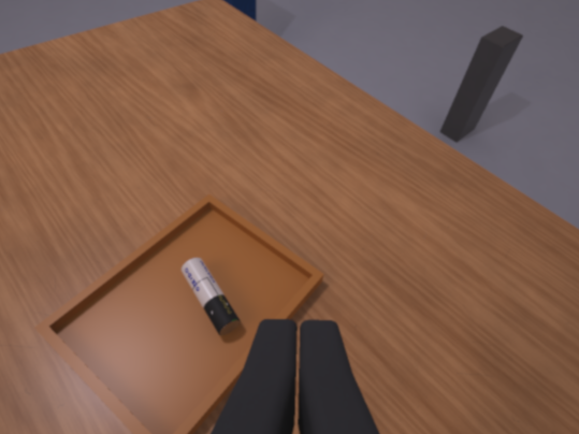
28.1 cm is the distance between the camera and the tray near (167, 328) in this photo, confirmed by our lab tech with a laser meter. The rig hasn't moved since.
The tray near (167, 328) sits 28.1 cm from the camera.
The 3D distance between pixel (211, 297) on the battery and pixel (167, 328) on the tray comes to 3.7 cm.
